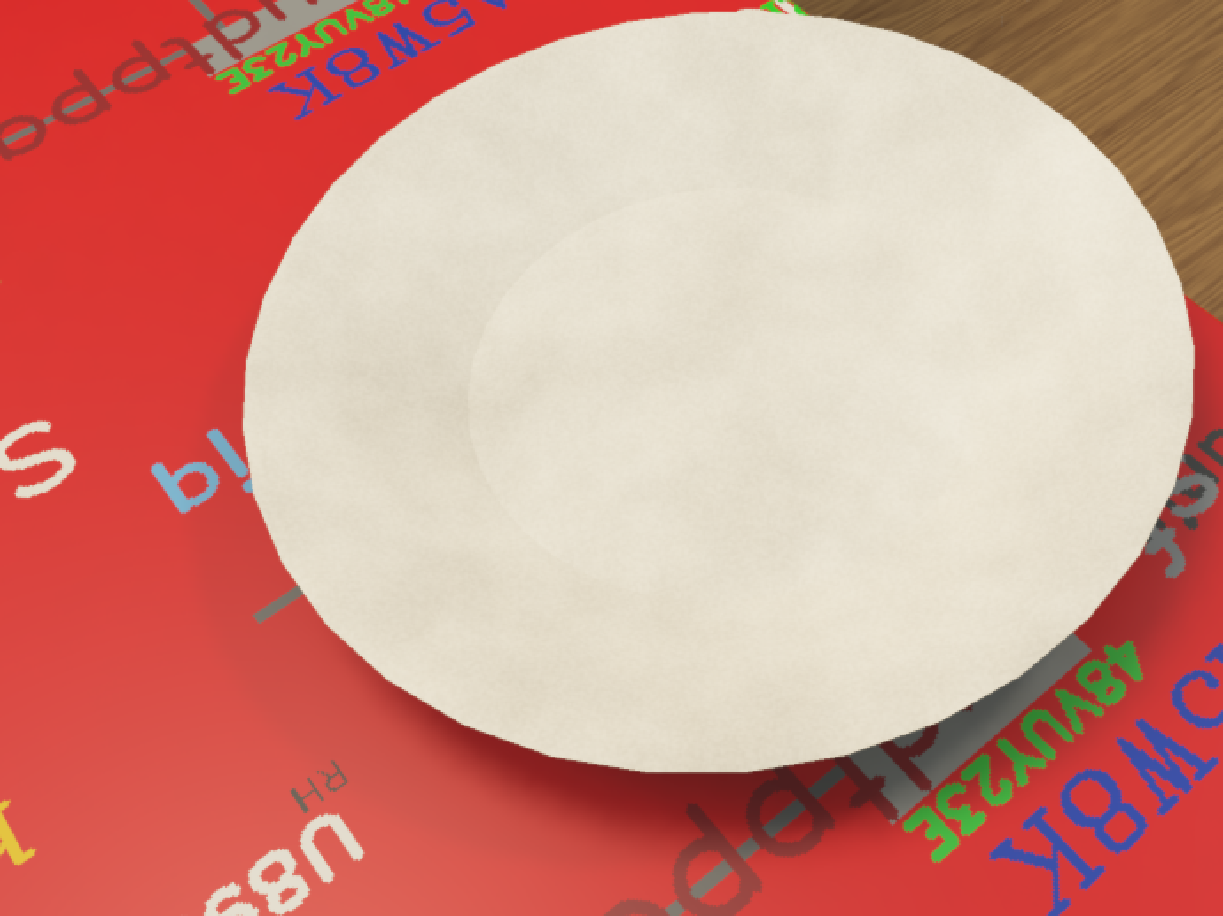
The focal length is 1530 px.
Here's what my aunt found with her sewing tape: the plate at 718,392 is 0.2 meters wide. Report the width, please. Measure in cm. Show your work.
Actual size = 20.0 cm (from the question)
Answer: 20.0 cm
